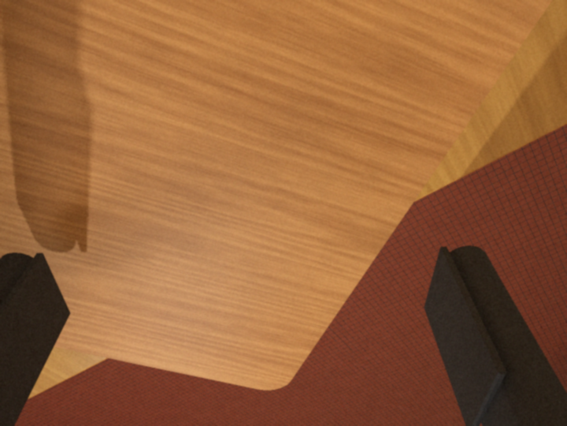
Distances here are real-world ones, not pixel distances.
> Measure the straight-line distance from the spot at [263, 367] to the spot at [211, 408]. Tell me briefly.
Straight line: 1.76m.
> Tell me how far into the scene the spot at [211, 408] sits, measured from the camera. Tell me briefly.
Roughly 1.725m from the viewpoint.
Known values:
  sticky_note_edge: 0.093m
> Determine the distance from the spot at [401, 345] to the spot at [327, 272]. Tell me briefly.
I get 1.484m.
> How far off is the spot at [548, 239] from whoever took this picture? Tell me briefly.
Close to 1.194m.
